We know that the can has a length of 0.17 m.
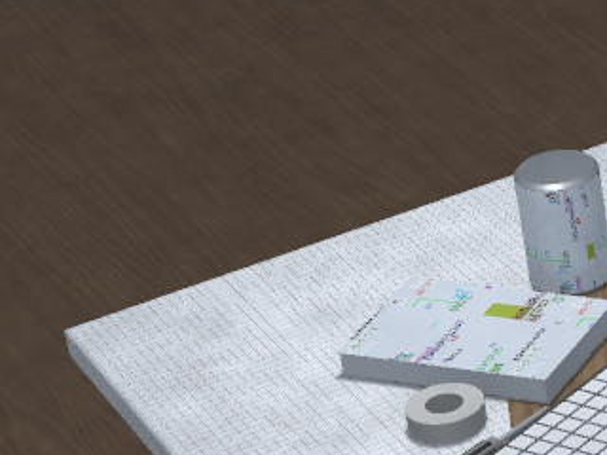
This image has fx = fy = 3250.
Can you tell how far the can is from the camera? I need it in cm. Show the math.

Real span: about 17.0 cm (given)
Edges: (553, 150), (573, 295)
Span in pixels = sqrt((573 - 553)^2 + (295 - 150)^2) = 146 px
Depth = focal length * real span / span in pixels = 3250 * 17.0 / 146 = 378.4 cm
